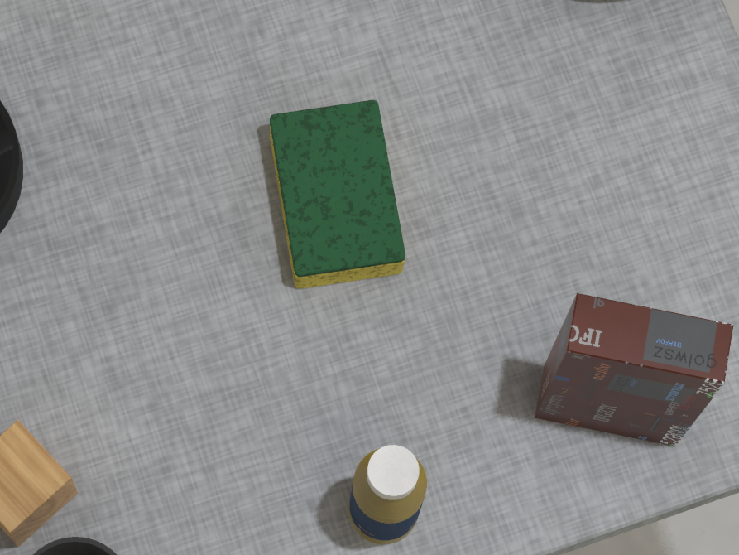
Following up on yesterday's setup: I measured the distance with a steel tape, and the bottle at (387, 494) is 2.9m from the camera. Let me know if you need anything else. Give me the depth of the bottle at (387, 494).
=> It's 2.9m.
